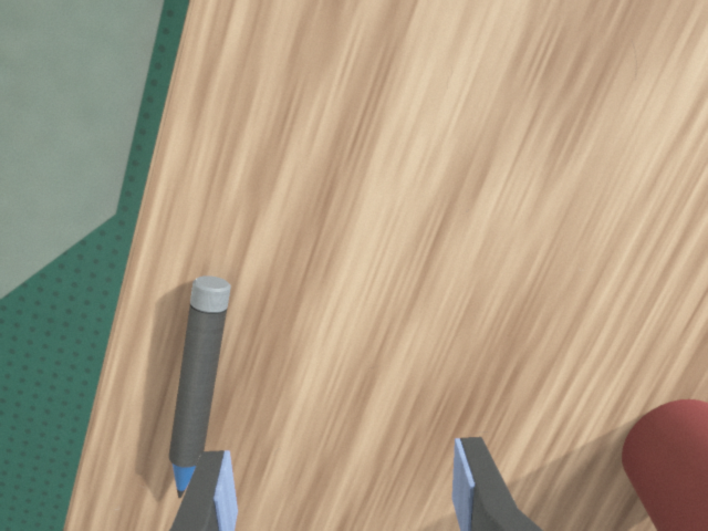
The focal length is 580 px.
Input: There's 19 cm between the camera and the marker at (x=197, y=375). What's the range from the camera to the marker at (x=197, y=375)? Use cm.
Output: I'll go with the given 19 cm.
